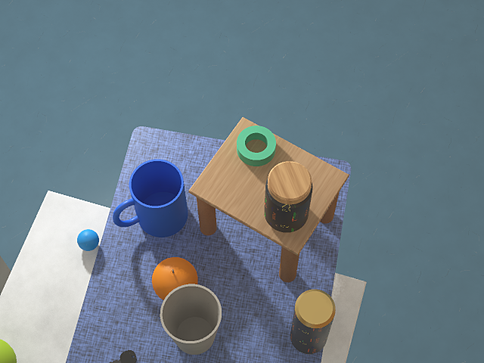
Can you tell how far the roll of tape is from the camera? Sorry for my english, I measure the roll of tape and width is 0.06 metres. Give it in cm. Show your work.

Physical span = 6.0 cm (from the question)
Endpoints: (237, 145), (275, 145)
Span in pixels = 275 - 237 = 38 px
Focal length ≈ 850 px
Depth = focal length * physical span / span in pixels = 850 * 6.0 / 38 = 134.2 cm
